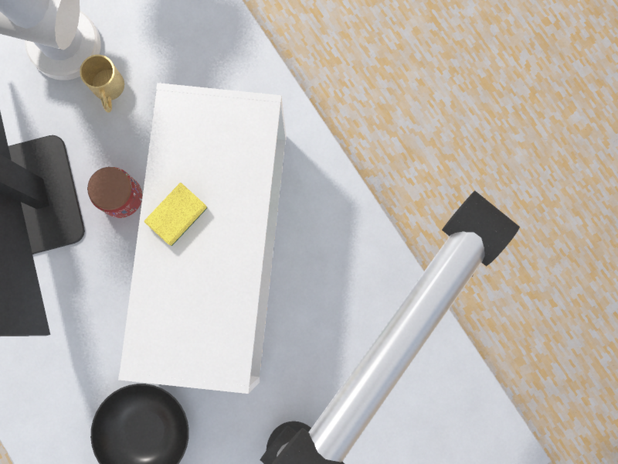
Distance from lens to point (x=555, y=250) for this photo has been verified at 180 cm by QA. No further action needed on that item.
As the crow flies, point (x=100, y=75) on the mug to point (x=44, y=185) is 19 cm.
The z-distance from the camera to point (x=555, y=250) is 180 cm.
